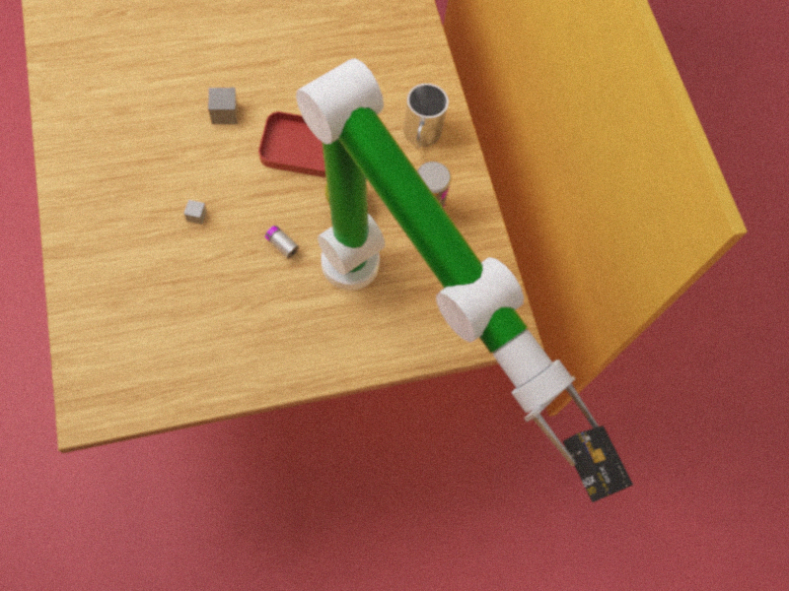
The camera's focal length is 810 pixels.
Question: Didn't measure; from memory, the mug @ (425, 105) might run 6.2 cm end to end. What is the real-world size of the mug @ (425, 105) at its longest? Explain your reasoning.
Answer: Distance from the camera: about 162.9 cm
Opposite edges: (421, 146), (430, 84)
Size in pixels = sqrt((430 - 421)^2 + (146 - 84)^2) = 63 px
Physical size = distance from the camera * size in pixels / focal length = 162.9 * 63 / 810 = 12.7 cm
